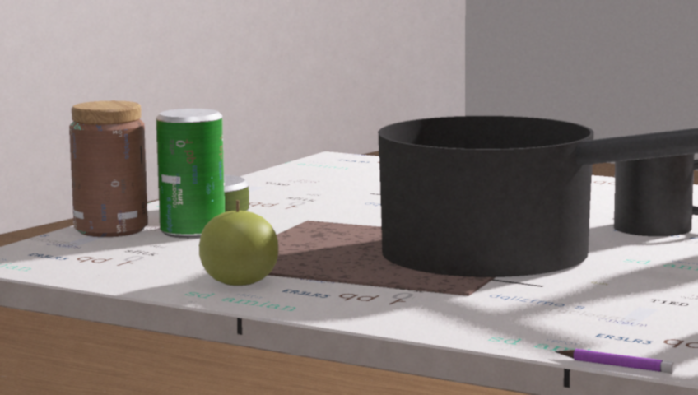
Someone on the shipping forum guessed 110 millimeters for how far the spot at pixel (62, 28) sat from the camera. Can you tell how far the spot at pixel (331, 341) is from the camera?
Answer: Roughly 1264 millimeters.
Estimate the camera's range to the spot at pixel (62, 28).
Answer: Roughly 5106 millimeters.
